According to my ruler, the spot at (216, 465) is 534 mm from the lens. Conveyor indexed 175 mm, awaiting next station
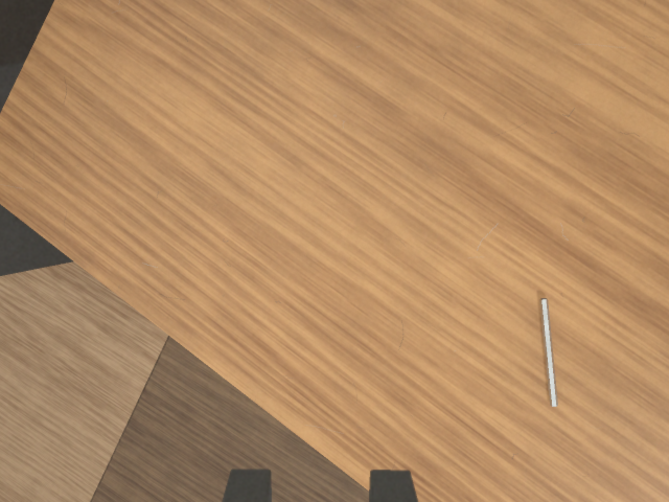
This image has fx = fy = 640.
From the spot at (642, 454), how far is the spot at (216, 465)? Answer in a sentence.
The straight-line distance between the spot at (642, 454) and the spot at (216, 465) is 325 mm.
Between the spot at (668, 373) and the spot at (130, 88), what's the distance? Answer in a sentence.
The straight-line distance between the spot at (668, 373) and the spot at (130, 88) is 451 mm.
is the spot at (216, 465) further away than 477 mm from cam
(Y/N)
Y.
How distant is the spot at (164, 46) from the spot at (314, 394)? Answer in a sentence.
Going straight from the spot at (314, 394) to the spot at (164, 46) covers 297 mm.
